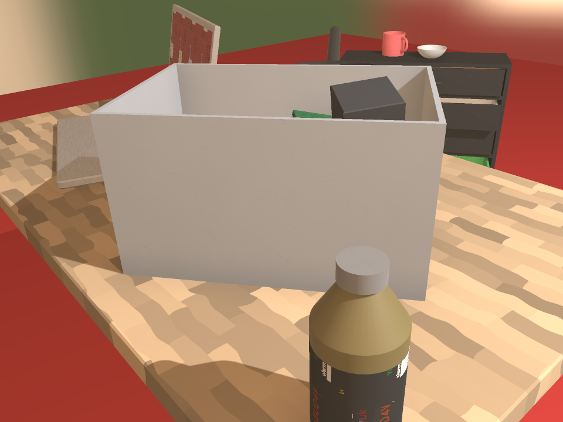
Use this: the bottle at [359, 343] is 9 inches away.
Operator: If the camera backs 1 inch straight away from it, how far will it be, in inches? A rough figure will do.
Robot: 10 inches
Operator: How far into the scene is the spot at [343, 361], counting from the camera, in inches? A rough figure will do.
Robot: 9 inches
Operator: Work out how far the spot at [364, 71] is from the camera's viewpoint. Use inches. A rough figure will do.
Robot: 18 inches
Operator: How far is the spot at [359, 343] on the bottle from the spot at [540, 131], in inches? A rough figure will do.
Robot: 103 inches
